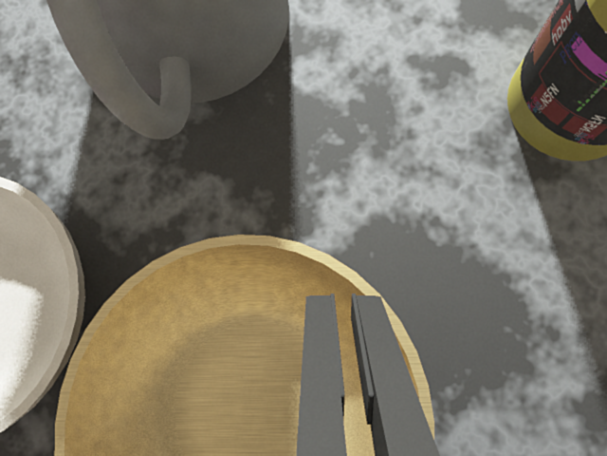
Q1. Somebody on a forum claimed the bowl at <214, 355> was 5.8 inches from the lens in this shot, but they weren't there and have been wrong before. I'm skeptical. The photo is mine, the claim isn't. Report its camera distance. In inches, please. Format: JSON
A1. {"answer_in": 6.6}

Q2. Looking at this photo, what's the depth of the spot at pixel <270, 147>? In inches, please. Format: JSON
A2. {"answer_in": 7.3}

